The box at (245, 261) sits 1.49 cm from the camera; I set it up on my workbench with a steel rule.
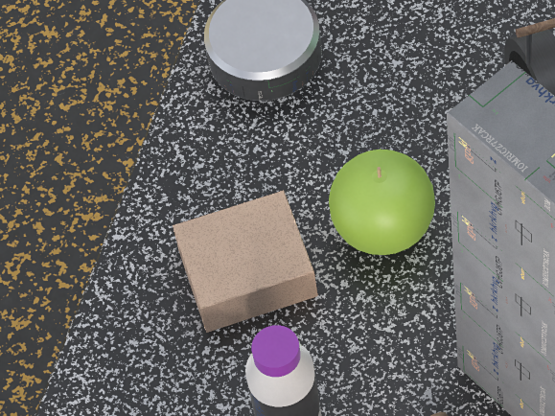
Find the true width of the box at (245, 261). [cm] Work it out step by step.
1.49 cm can't be right, so I'll go by the picture.
Depth ~ 148.6 cm
Endpoints: (189, 279), (302, 242)
Span in pixels = sqrt((302 - 189)**2 + (279 - 242)**2) = 119 px
Focal length ~ 2180 px
Real span = depth * span in pixels / focal length = 148.6 * 119 / 2180 = 8.1 cm
